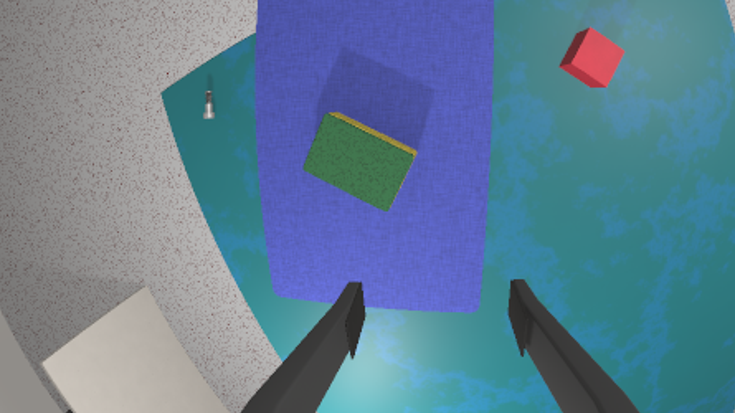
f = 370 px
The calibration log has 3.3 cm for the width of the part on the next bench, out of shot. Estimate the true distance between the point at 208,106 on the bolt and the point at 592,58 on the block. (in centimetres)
About 45.4 cm
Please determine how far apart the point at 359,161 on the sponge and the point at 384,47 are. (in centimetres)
About 13.1 cm
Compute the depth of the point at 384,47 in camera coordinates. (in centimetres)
About 37.8 cm
